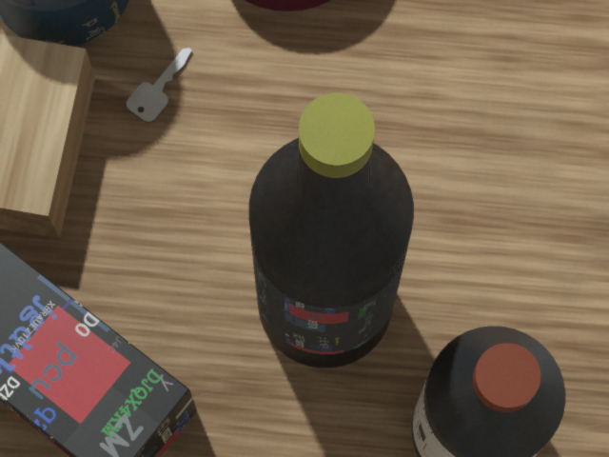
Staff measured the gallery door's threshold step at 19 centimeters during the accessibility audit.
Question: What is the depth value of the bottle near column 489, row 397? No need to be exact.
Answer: Approx. 78 centimeters.

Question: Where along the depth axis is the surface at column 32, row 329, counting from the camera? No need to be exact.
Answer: Approx. 89 centimeters.

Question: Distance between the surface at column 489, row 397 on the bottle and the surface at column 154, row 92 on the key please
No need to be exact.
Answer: Approx. 31 centimeters.

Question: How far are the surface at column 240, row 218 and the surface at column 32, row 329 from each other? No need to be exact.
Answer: Approx. 15 centimeters.

